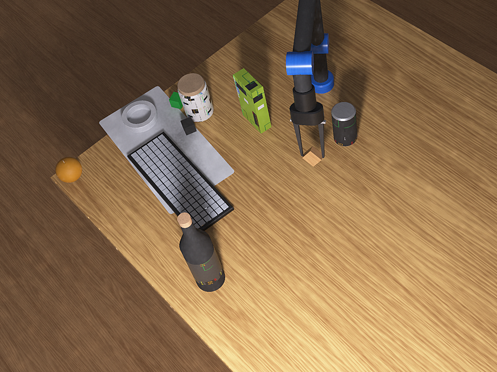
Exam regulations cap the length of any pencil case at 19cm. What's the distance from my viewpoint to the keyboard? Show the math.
Physical size ≈ 13.0 cm
Endpoints: (162, 199), (196, 168)
Apparent size = √((196 − 162)² + (199 − 168)²) = 46 px
Focal length ≈ 720 px
Depth = focal length × physical size / apparent size = 720 × 13.0 / 46 = 203.5 cm
